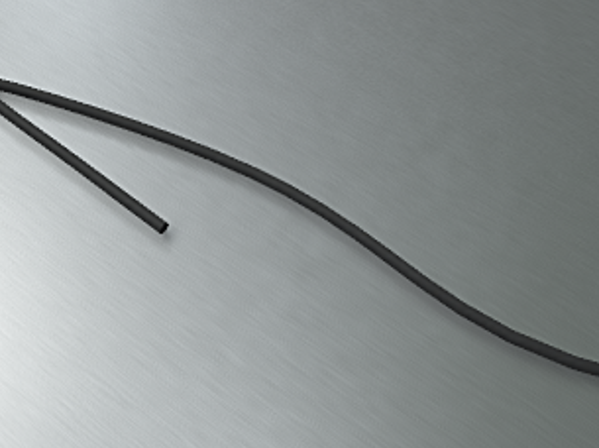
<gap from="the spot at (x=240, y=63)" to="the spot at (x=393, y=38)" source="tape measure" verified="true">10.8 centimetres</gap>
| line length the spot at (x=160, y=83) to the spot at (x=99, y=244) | 12.1 centimetres. |
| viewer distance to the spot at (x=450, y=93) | 43.8 centimetres. |
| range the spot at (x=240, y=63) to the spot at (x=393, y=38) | 10.8 centimetres. |
